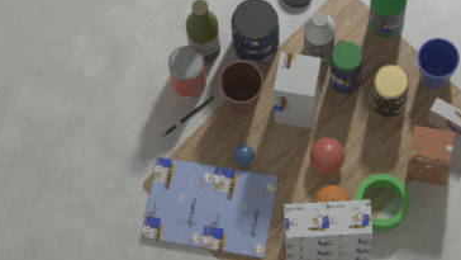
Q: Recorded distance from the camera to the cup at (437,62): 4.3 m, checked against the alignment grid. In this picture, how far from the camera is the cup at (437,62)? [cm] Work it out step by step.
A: Distance ≈ 430.0 cm (given)
There's nothing to calculate: the depth is 430.0 cm.
